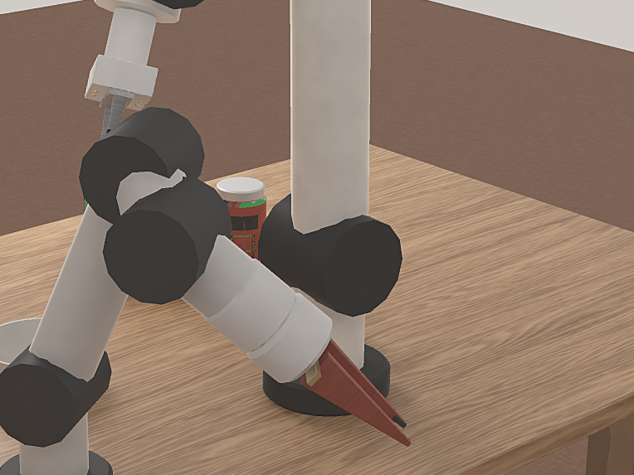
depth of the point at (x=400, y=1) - 26 ft
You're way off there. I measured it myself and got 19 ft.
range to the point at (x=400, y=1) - 19 ft
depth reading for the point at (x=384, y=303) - 6 ft
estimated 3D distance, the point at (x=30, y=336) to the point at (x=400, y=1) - 14 ft
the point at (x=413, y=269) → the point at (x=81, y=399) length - 2 ft
